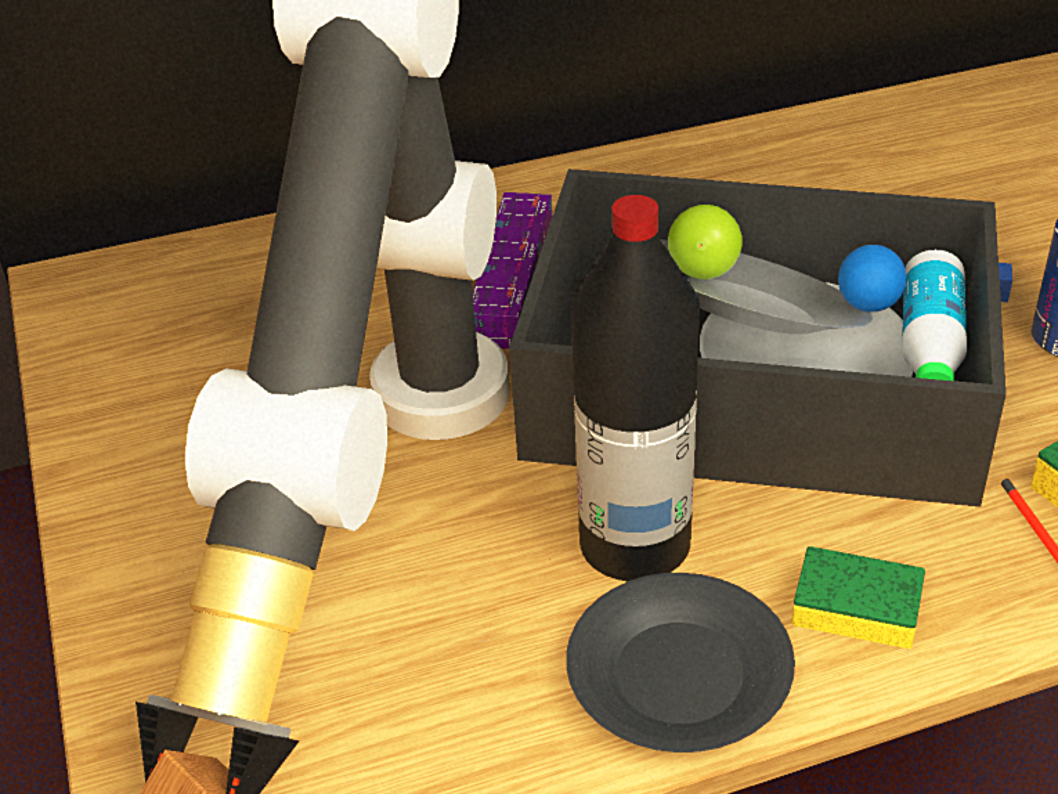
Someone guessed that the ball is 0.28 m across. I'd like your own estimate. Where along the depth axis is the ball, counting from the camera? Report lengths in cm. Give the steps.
Physical span ≈ 5.4 cm
Endpoints: (838, 278), (905, 278)
Apparent span = 905 - 838 = 67 px
Focal length ≈ 1480 px
Depth = focal length * physical span / apparent span = 1480 * 5.4 / 67 = 119.3 cm
